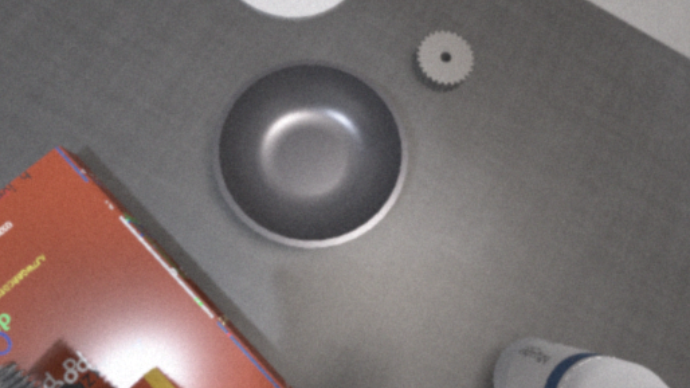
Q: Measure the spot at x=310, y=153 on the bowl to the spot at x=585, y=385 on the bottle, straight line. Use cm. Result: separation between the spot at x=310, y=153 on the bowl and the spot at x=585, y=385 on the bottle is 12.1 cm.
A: 12.1 cm
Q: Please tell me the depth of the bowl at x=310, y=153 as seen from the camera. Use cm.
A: 18.5 cm
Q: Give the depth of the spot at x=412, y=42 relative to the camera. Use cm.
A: 20.2 cm
